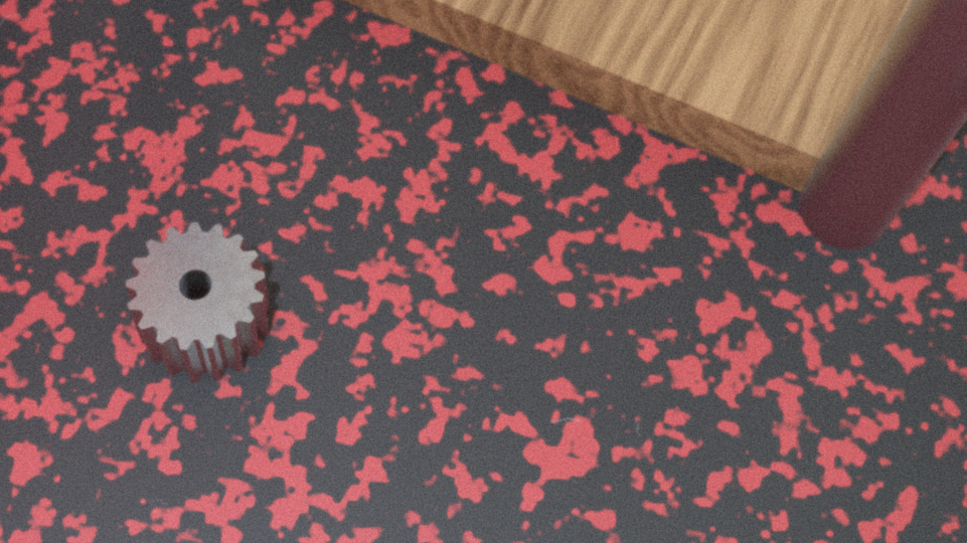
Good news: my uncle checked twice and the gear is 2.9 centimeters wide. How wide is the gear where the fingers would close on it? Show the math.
Real size ~ 2.9 cm (from the question)
No estimate is needed, so the answer is 2.9 cm.
